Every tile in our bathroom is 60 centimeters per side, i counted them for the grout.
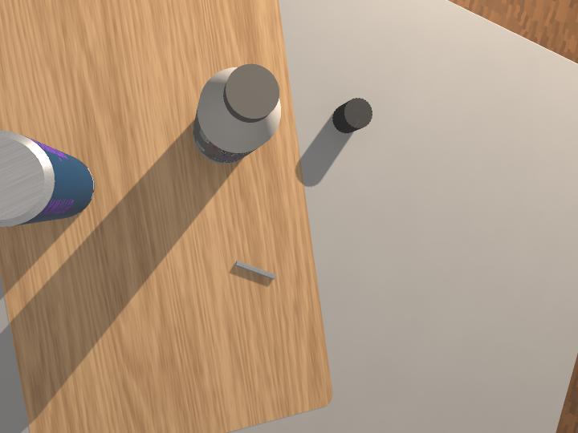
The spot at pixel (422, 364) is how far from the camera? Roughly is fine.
46 centimeters
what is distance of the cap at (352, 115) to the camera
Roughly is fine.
40 centimeters
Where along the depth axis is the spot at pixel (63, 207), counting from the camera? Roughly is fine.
29 centimeters
